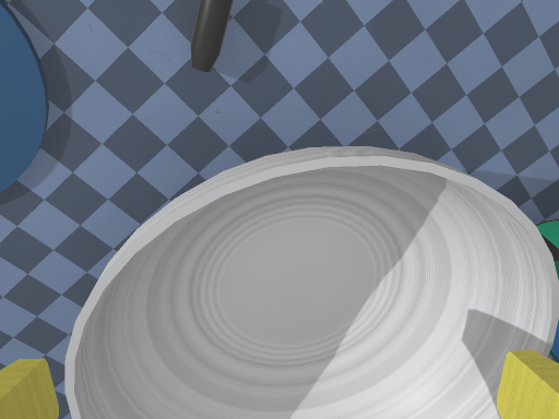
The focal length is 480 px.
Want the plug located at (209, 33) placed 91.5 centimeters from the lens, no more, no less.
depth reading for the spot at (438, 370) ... 23.8 centimeters
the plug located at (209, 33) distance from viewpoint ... 16 centimeters
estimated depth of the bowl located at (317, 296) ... 23.5 centimeters
